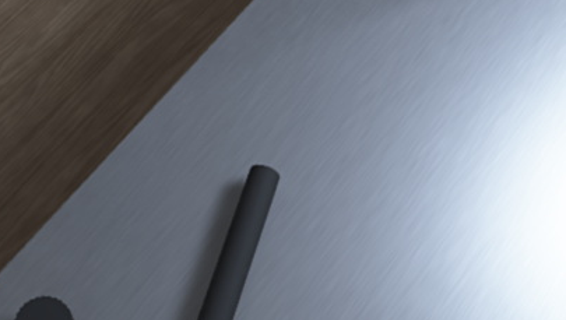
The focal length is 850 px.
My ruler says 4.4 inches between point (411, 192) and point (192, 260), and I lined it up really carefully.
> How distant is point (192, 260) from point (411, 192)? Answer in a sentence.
The Euclidean distance from point (411, 192) to point (192, 260) measures 4.4 inches.
